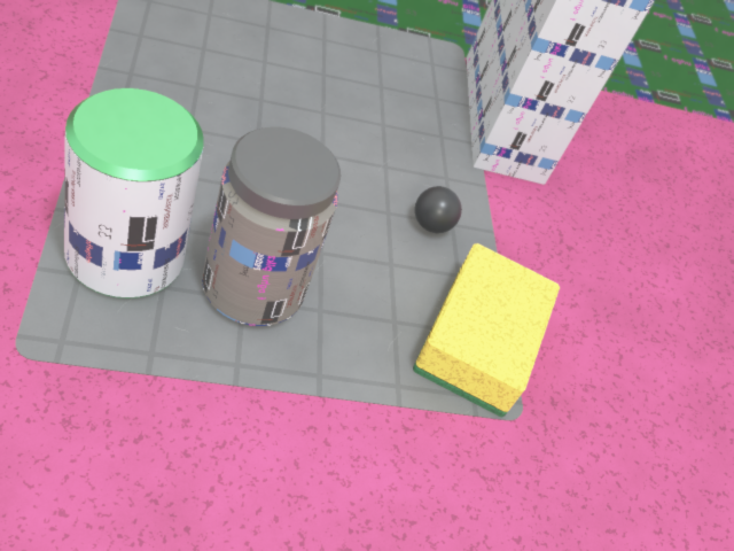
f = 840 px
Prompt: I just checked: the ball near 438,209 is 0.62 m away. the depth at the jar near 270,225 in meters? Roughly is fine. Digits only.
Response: 0.47

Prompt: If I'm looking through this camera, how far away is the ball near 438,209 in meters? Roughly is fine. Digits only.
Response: 0.62

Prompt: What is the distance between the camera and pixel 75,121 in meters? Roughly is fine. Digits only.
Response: 0.46

